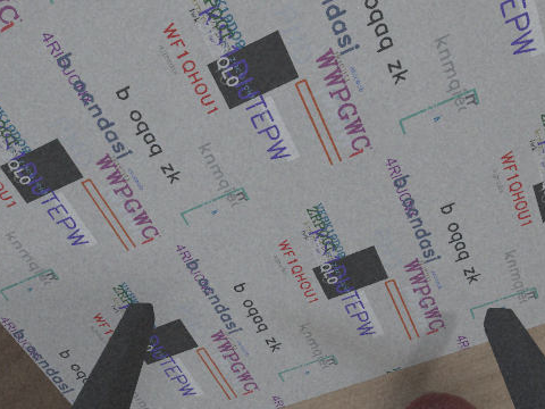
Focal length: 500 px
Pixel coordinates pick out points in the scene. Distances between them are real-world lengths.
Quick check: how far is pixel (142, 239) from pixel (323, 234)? The distance is about 2 inches.
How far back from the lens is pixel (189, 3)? I'd say 5 inches.
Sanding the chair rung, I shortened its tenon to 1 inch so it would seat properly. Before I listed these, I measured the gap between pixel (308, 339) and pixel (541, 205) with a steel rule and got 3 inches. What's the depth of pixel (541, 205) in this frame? It's 5 inches away.
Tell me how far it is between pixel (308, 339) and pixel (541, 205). Straight line: 3 inches.
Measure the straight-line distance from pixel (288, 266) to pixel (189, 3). It comes to 3 inches.
